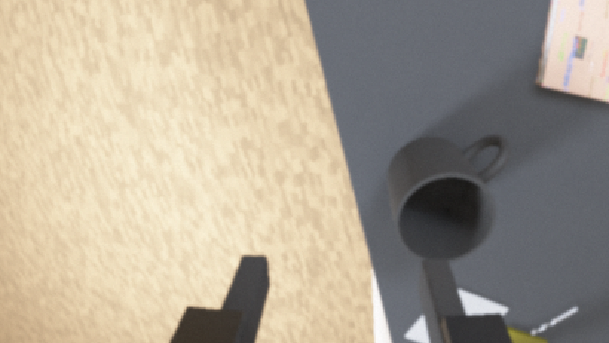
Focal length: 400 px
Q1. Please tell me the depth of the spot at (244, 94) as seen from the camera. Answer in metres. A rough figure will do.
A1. 1.17

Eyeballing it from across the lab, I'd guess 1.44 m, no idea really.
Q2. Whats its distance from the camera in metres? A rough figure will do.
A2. 1.17

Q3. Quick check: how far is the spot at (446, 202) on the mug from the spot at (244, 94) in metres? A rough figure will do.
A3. 0.91

